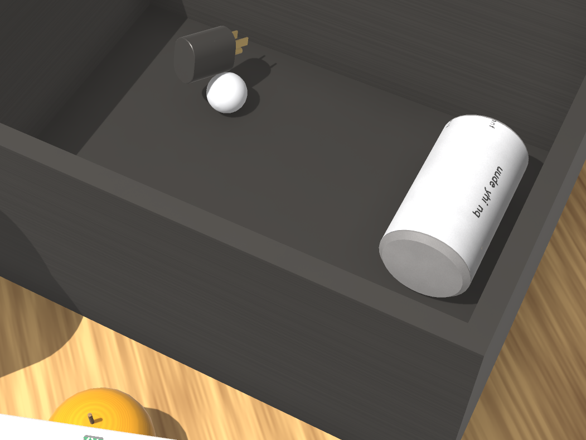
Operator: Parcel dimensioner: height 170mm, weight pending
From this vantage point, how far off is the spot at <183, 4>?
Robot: 873mm
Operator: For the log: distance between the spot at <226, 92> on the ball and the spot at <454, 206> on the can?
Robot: 211mm
